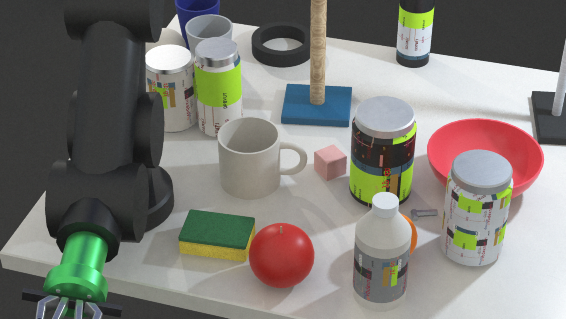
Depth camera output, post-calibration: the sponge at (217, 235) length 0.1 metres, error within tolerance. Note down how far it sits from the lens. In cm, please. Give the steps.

Physical span = 10.0 cm (from the question)
Endpoints: (181, 230), (251, 240)
Span in the image = √((251 − 181)² + (240 − 230)²) = 71 px
Focal length ≈ 1020 px
Depth = focal length × physical span / span in the image = 1020 × 10.0 / 71 = 143.7 cm
